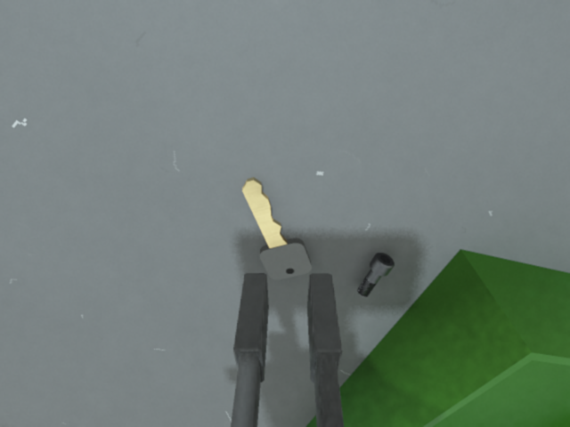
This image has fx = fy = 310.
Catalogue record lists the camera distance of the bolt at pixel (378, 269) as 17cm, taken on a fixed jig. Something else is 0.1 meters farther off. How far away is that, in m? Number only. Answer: 0.27
